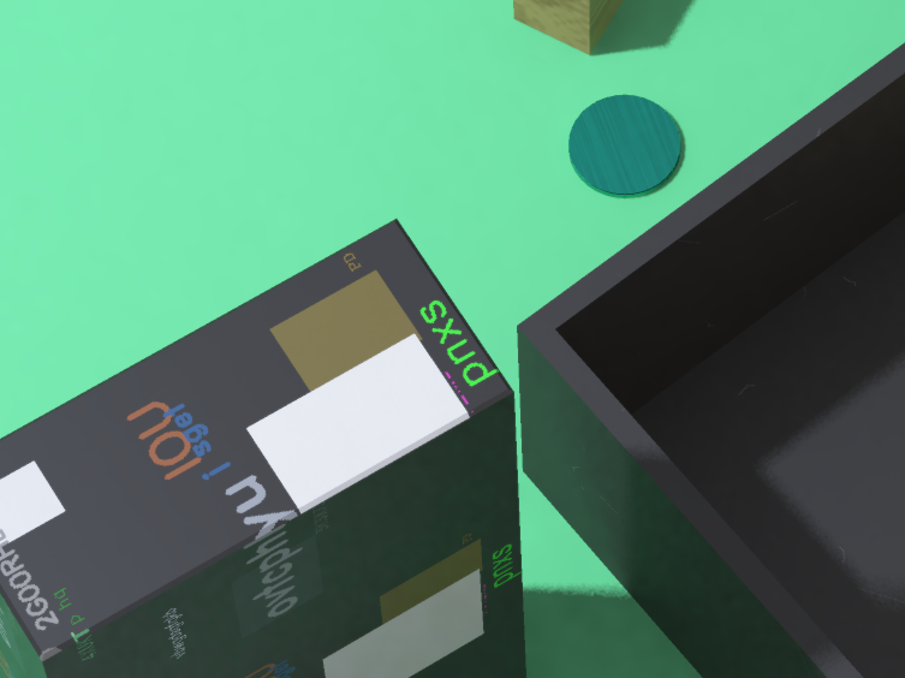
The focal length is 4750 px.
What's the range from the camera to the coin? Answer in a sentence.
That's 105.7 centimetres.
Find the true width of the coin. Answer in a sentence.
That'd be about 2.5 centimetres.
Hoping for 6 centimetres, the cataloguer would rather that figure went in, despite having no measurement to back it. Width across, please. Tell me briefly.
Around 2.5 centimetres across.
